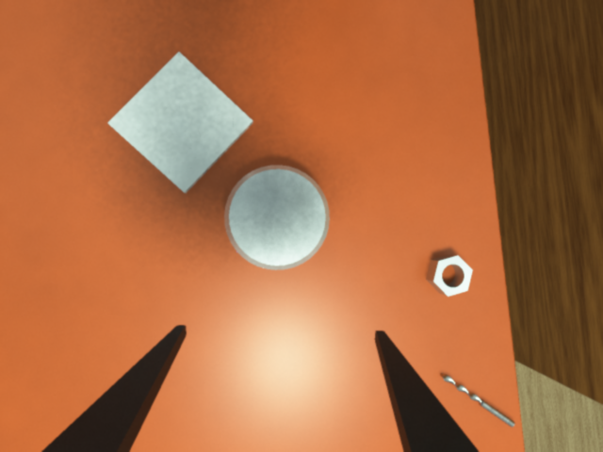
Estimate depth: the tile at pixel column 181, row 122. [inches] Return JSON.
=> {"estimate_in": 13}
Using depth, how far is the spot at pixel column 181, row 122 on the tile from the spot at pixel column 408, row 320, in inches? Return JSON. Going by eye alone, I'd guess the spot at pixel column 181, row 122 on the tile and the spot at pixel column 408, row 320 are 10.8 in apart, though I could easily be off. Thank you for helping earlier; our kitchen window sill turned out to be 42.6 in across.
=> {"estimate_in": 10.5}
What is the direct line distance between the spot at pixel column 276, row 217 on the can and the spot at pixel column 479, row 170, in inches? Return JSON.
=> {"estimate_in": 7.8}
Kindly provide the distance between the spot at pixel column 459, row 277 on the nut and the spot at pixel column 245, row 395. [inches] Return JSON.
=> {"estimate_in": 8.5}
